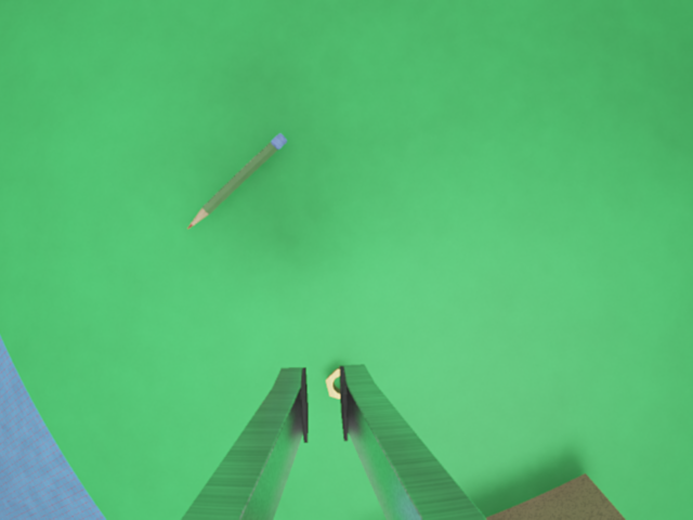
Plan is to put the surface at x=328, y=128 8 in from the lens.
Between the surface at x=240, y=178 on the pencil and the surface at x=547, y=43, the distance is 10 in.
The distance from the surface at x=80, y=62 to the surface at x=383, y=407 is 15 in.
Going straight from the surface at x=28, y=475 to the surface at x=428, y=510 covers 61 in.
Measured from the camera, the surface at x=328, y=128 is 11 in away.
